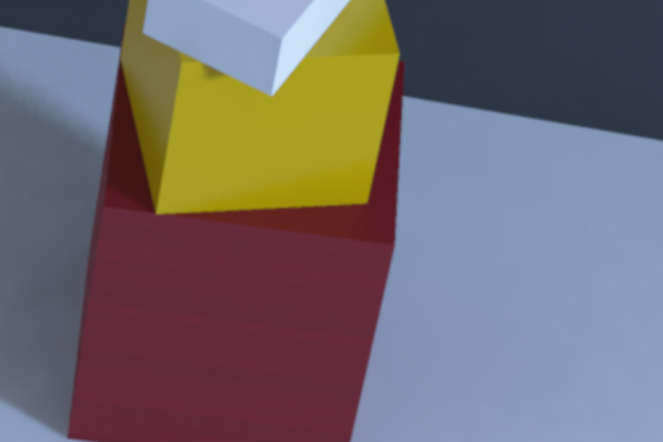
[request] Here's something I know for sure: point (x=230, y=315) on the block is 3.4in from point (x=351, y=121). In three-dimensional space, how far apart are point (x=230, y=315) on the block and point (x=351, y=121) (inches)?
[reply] The answer is 3.4in.
